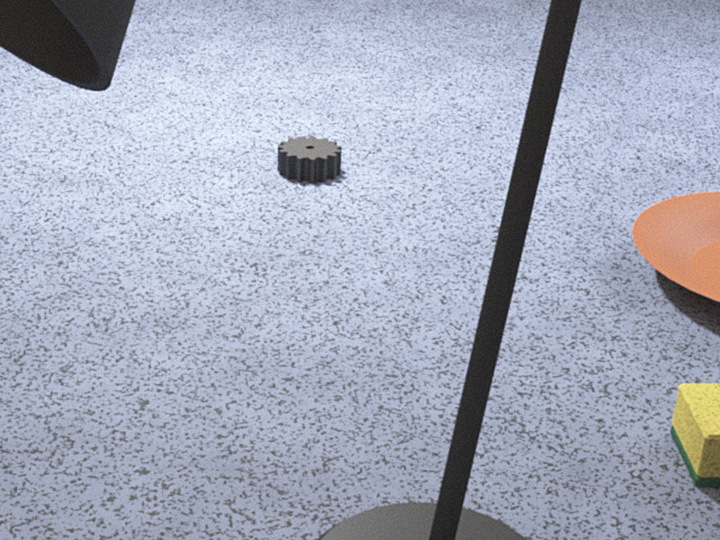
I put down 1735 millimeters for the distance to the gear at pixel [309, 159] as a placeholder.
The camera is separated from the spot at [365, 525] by 612 millimeters.
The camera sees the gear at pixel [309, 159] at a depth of 1037 millimeters.
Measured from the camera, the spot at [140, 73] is 1281 millimeters away.
